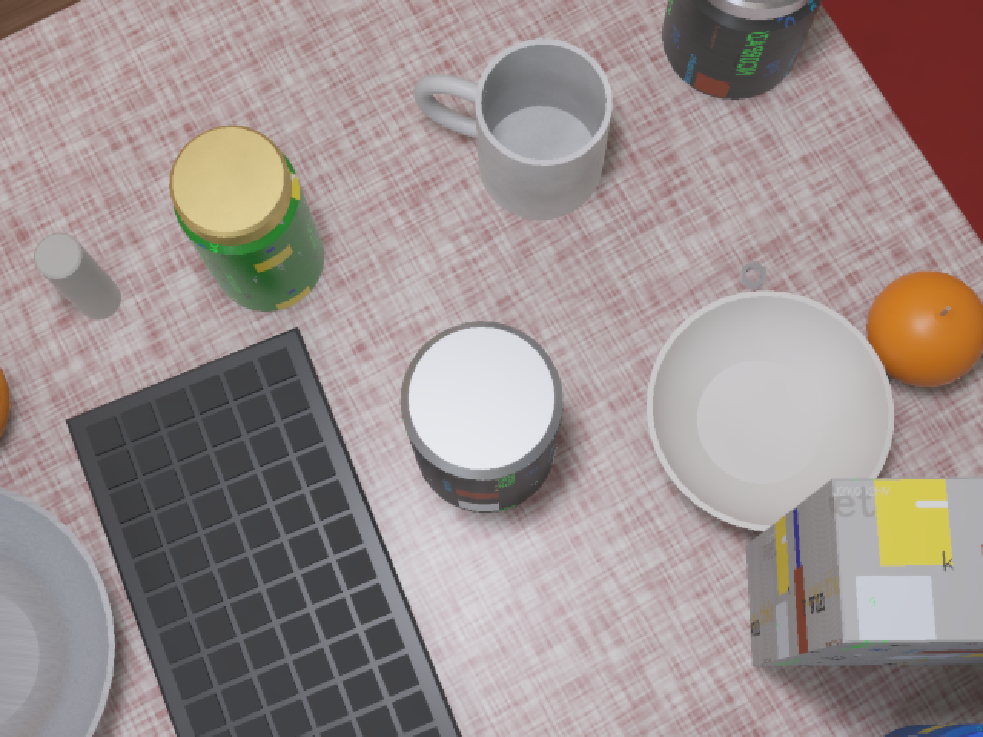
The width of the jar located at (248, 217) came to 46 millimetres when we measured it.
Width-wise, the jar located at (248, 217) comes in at 46 millimetres.
